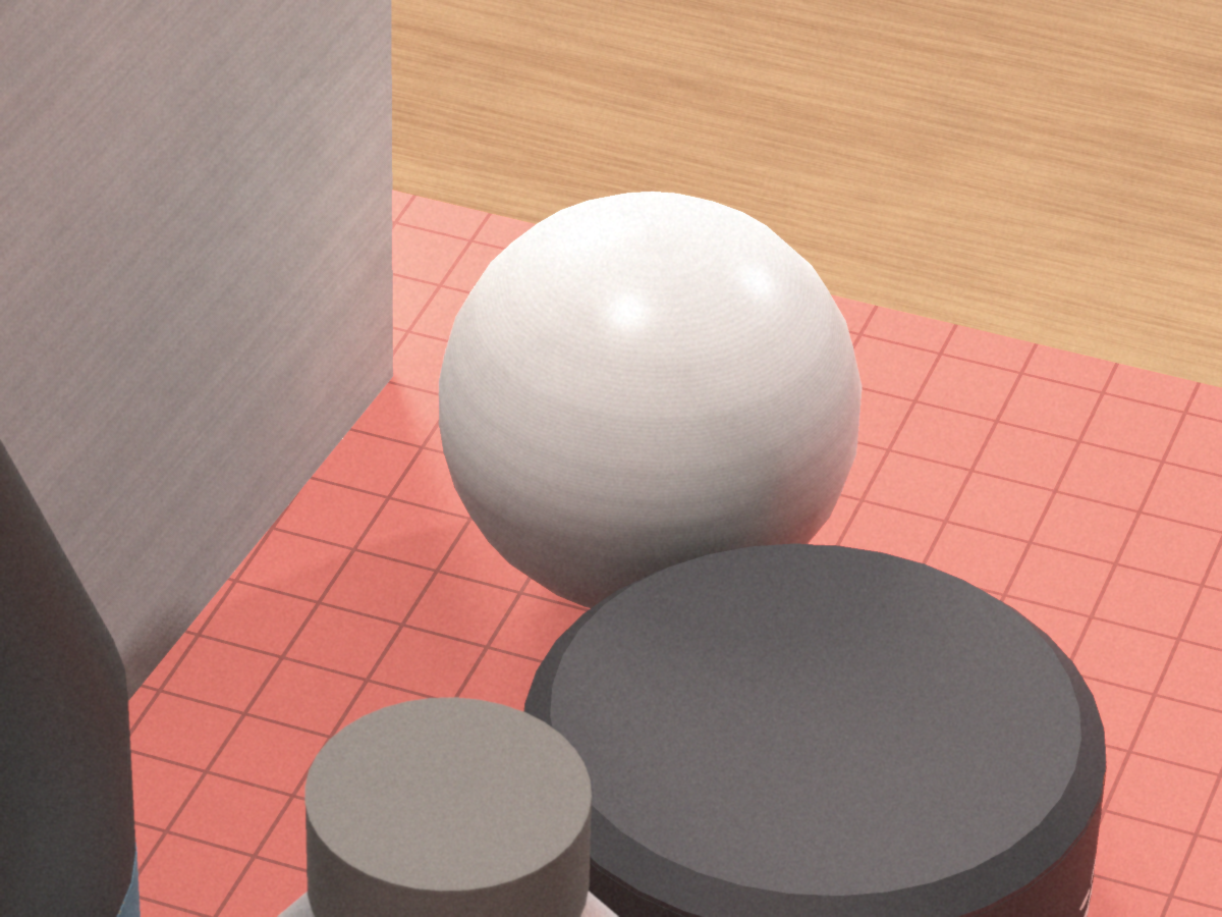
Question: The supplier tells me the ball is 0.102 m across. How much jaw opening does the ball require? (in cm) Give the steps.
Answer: Real size = 10.2 cm, as given
Answer: 10.2 cm
